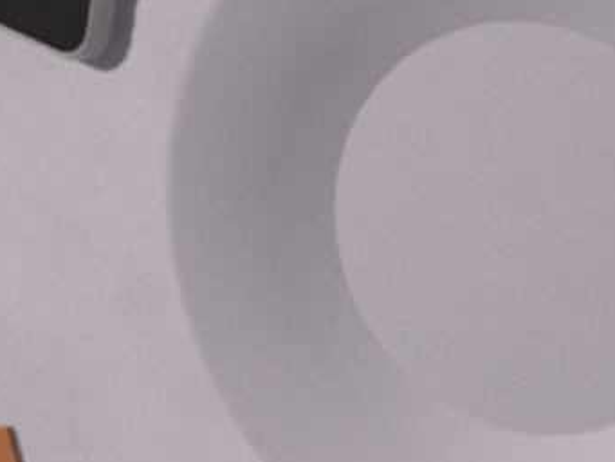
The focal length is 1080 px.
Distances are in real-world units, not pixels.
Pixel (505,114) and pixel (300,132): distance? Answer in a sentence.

Measured in 3D, the distance from pixel (505,114) to pixel (300,132) is 5.1 cm.

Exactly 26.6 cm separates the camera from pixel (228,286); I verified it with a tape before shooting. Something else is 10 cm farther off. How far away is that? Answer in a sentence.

That would be 36.6 cm.

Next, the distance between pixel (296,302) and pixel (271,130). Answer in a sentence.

The distance from pixel (296,302) to pixel (271,130) is 4.2 cm.

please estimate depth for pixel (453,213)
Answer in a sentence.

In camera coordinates, pixel (453,213) has a depth of 24.2 cm.

